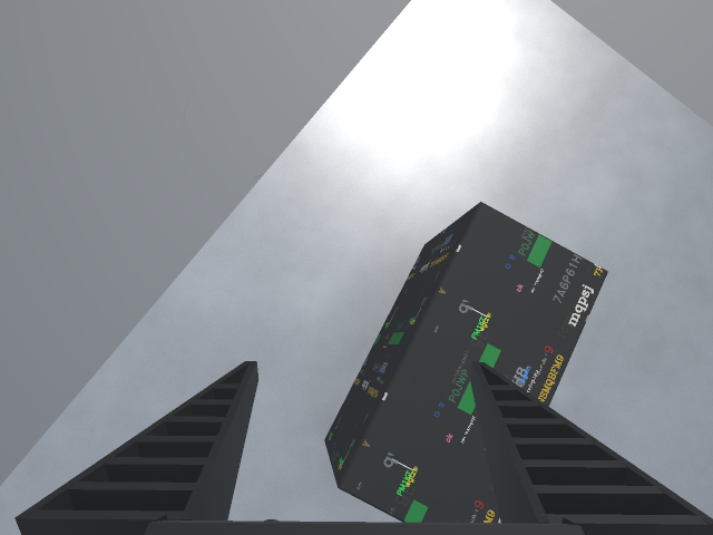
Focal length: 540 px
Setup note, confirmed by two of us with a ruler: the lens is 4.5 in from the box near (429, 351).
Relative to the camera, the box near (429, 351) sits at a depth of 4.5 in.
